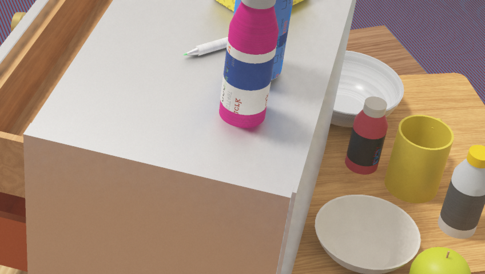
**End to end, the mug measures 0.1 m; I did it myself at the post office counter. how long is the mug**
0.1 m

